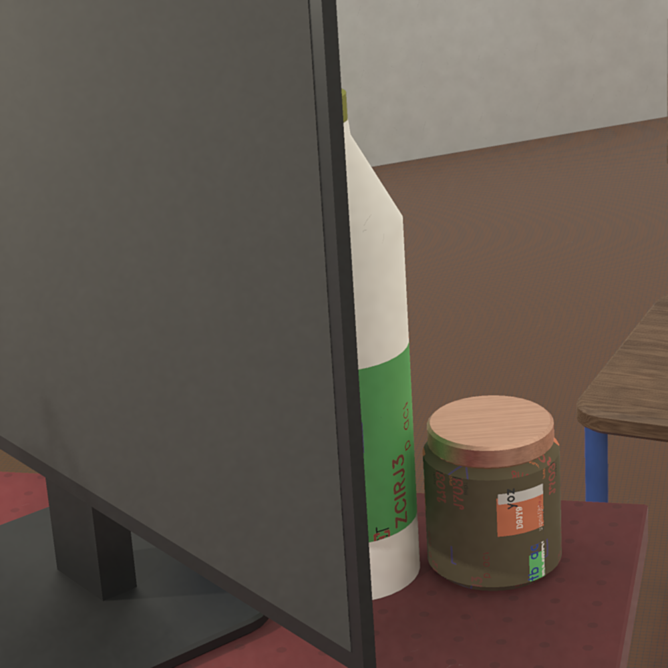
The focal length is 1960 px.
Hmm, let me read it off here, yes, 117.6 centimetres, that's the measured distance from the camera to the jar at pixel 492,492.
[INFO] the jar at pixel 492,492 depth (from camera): 117.6 centimetres.
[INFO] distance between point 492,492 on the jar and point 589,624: 9.7 centimetres.
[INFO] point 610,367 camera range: 247.9 centimetres.
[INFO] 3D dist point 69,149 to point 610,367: 151.3 centimetres.
